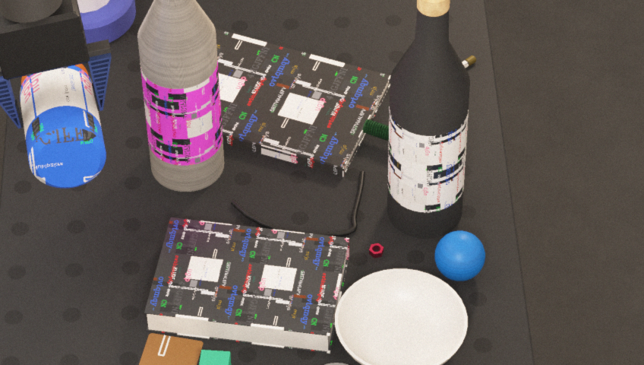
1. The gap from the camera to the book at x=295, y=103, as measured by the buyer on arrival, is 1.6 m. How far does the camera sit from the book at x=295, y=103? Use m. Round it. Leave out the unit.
1.6
